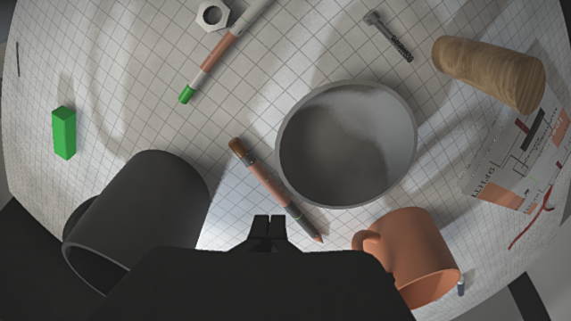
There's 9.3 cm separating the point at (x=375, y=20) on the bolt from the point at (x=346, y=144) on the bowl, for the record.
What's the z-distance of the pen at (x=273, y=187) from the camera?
19.4 cm

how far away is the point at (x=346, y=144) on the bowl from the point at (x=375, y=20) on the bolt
9.3 cm

